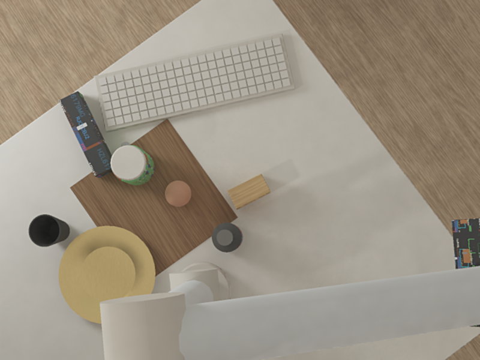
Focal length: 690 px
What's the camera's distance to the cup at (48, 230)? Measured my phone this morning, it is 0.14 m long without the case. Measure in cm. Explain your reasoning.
Actual size ≈ 8.2 cm
Opposite edges: (29, 236), (65, 222)
Apparent size = √((65 - 29)² + (236 - 222)²) = 39 px
Distance from the camera = focal length × actual size / apparent size = 690 × 8.2 / 39 = 145.1 cm
